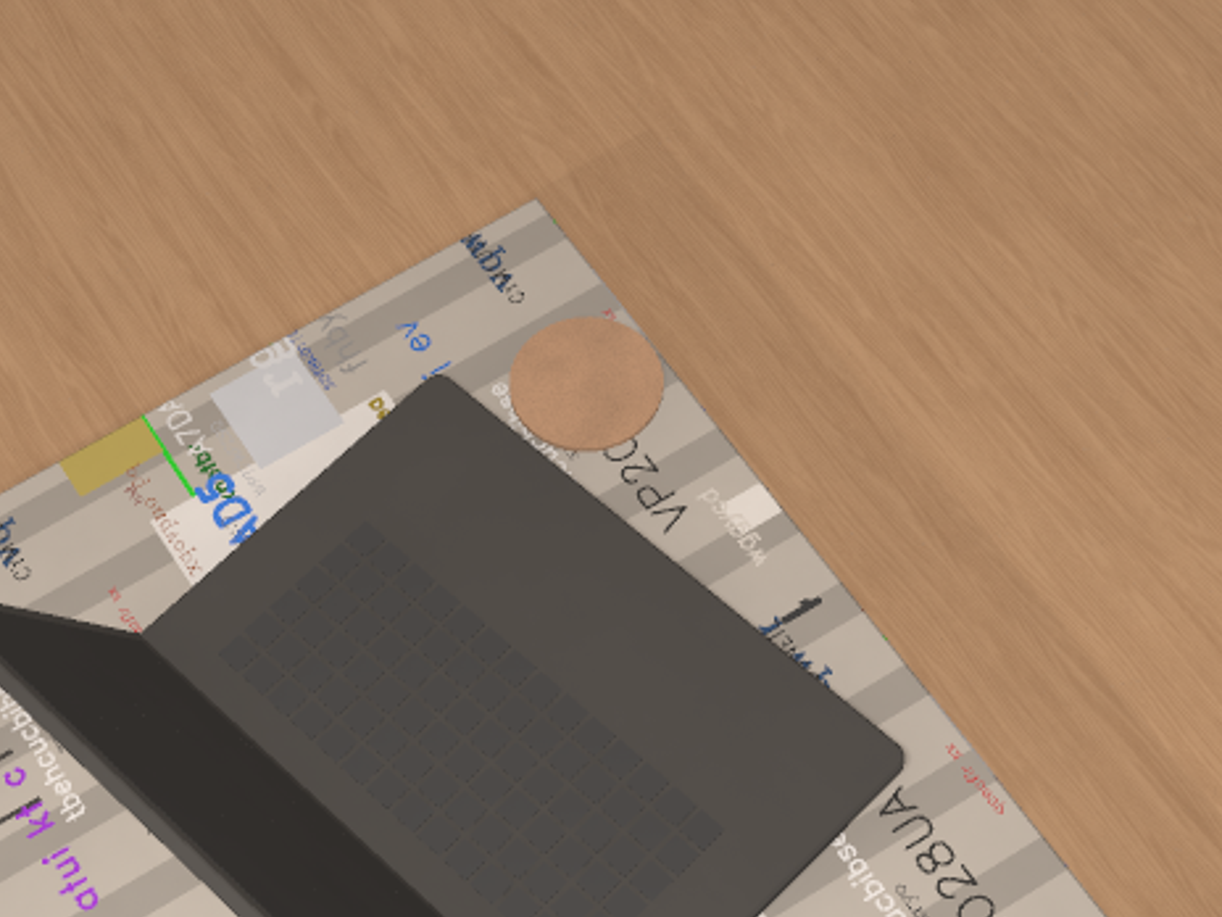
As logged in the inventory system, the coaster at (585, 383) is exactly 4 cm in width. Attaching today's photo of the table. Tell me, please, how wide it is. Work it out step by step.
Real size ≈ 4.0 cm (from the question)
There's nothing to calculate: the width is 4.0 cm.
